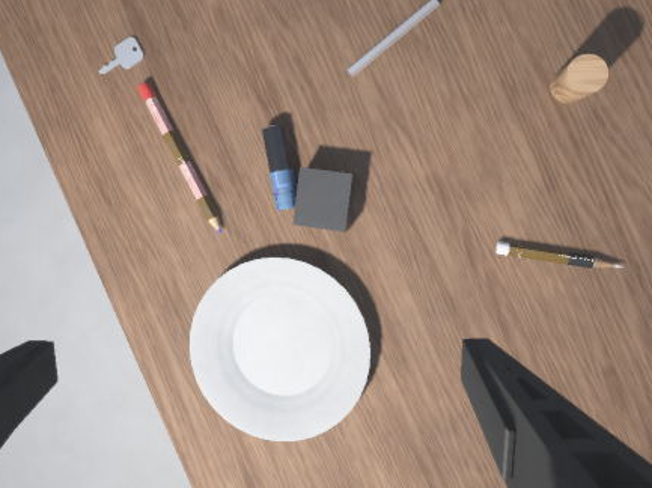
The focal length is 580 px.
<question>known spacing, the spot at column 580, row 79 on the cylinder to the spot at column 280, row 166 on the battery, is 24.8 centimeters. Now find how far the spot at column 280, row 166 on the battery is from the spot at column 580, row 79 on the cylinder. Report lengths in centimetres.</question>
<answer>24.8 centimeters</answer>
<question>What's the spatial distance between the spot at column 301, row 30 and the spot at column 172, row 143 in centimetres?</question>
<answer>15.5 centimeters</answer>
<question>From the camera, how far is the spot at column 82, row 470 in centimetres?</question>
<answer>151.9 centimeters</answer>
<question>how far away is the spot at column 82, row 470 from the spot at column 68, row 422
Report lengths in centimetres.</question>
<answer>12.5 centimeters</answer>
